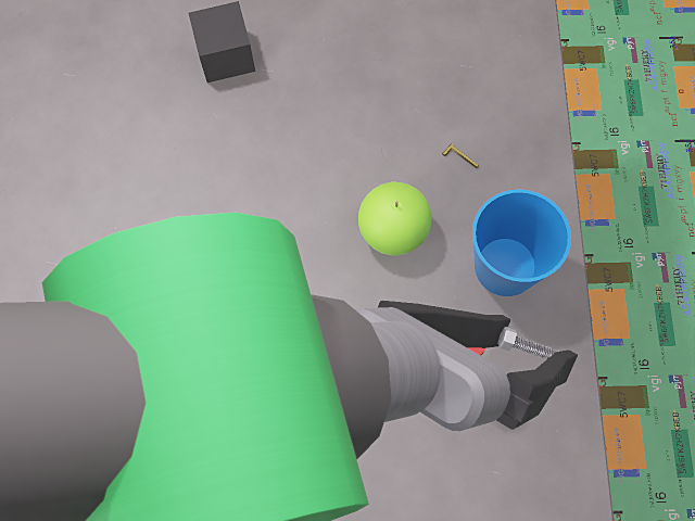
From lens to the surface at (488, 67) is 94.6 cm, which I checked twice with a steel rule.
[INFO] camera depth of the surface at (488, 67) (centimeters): 94.6
